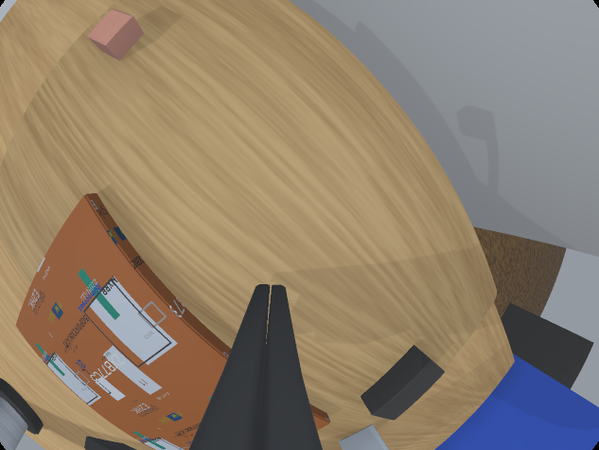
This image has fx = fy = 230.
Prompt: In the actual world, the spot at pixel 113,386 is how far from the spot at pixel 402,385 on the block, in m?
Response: 0.194

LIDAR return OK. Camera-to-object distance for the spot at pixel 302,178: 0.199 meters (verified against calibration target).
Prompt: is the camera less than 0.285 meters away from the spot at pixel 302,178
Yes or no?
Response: Yes

